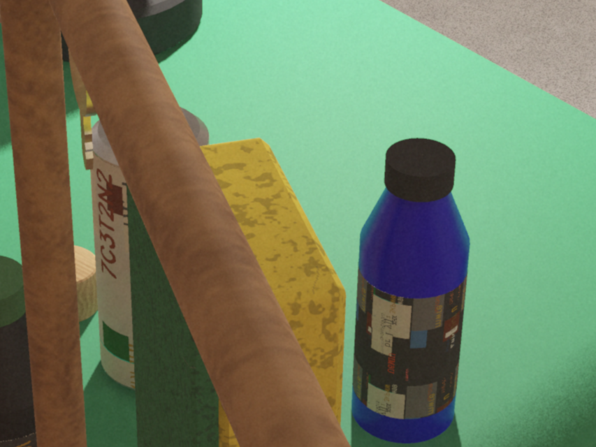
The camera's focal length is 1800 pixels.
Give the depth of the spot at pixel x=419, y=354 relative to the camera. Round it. approximately 80 cm
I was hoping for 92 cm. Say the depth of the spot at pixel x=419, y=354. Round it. approximately 80 cm
